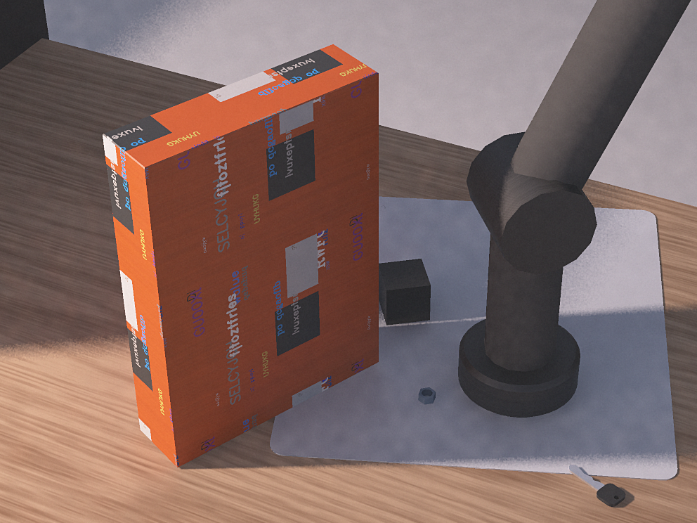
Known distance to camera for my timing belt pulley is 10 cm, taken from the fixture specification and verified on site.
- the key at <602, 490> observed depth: 119 cm.
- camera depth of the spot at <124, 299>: 117 cm.
